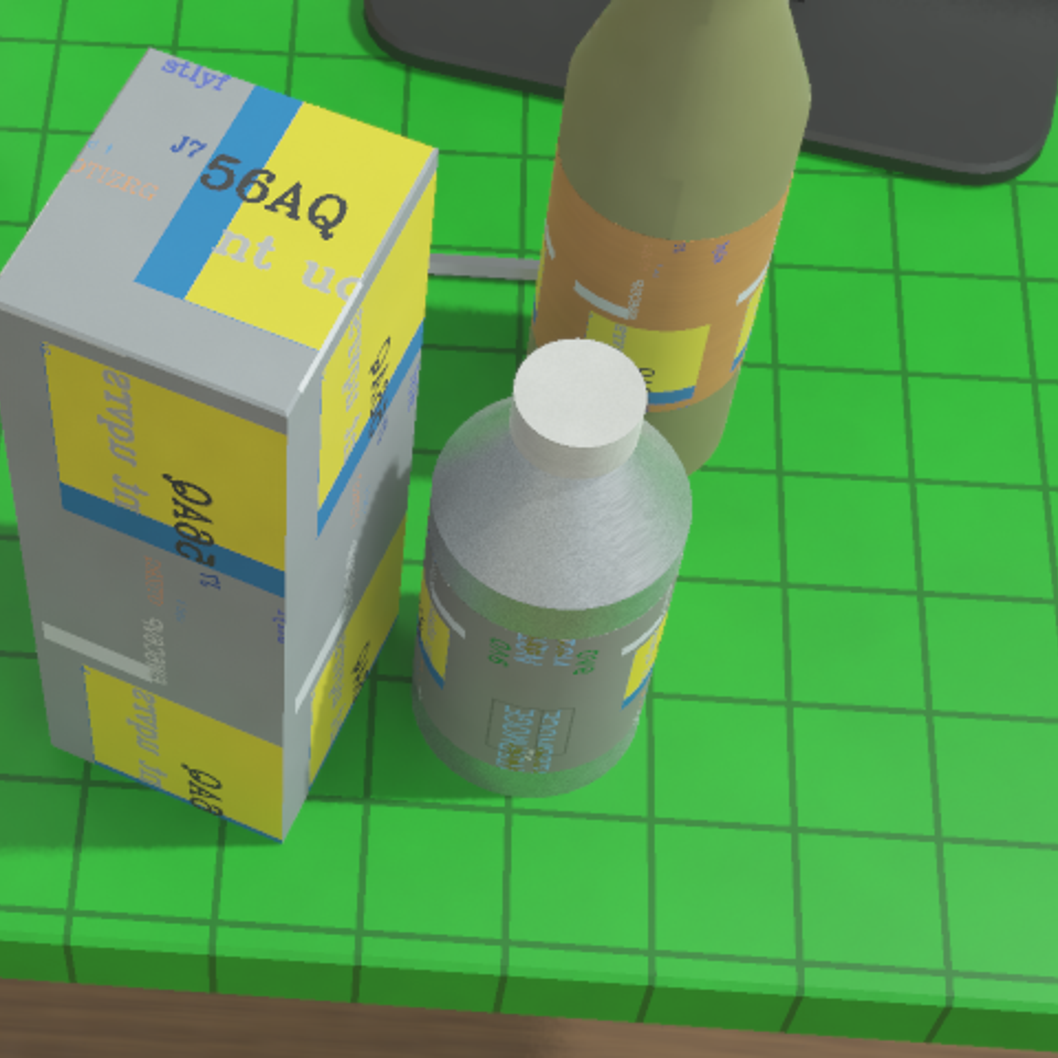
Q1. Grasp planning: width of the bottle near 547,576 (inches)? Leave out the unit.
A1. 2.4

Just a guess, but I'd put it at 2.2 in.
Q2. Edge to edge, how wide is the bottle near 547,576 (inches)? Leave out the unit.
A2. 2.4

